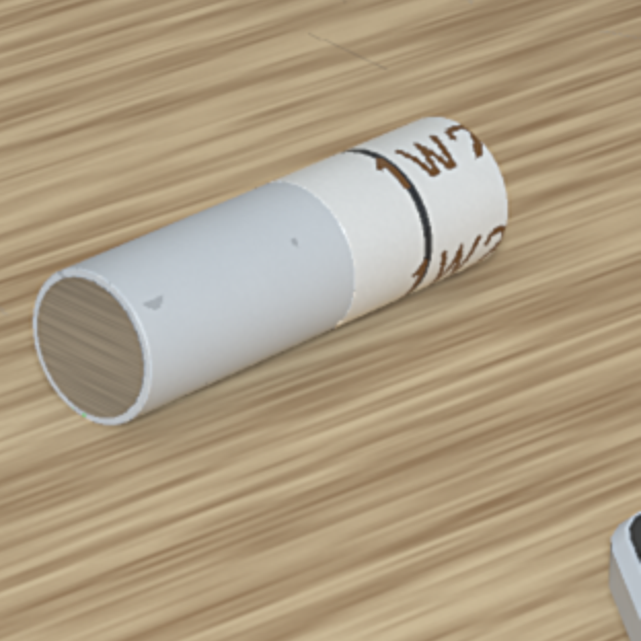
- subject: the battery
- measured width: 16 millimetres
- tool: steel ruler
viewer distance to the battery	523 millimetres
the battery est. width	16 millimetres
